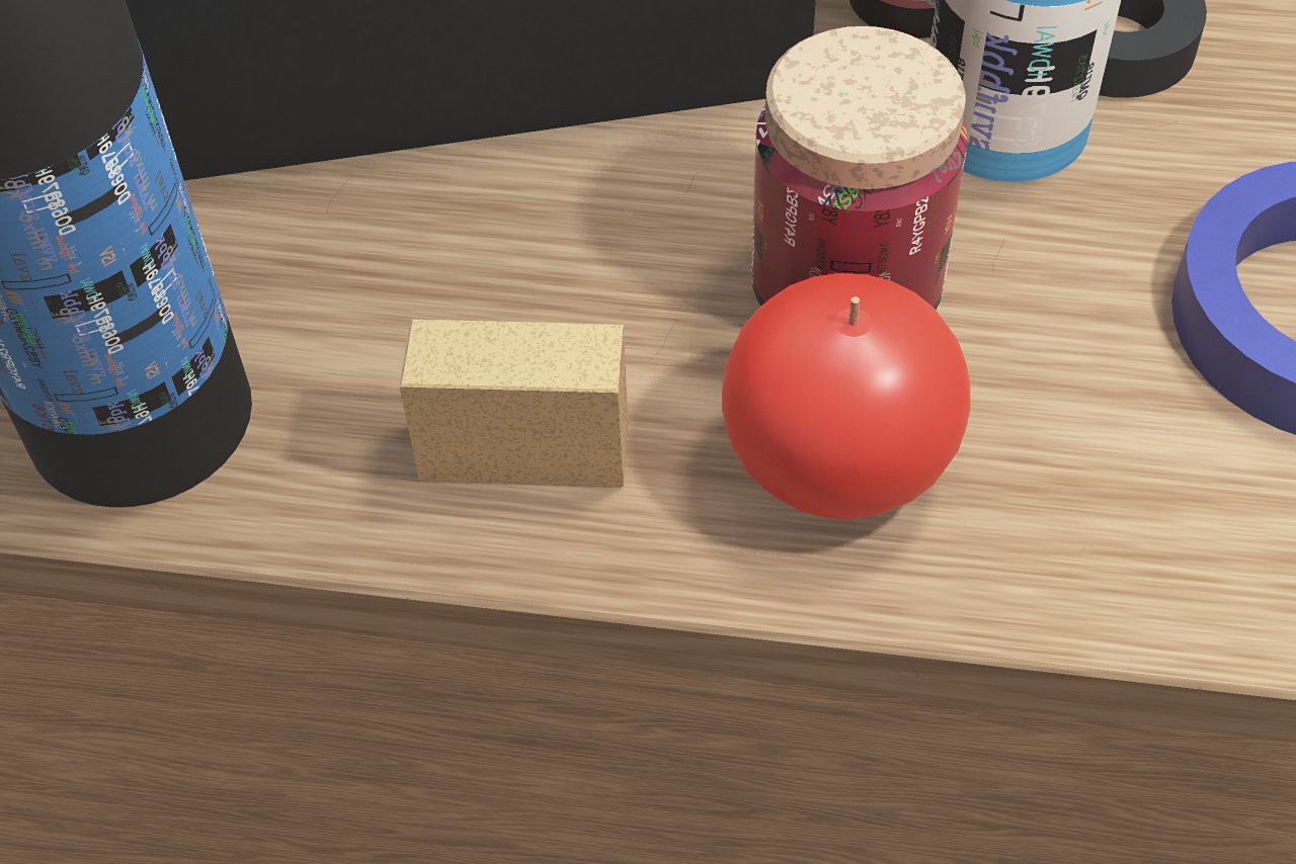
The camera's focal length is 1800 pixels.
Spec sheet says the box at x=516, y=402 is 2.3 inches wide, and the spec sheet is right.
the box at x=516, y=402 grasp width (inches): 2.3
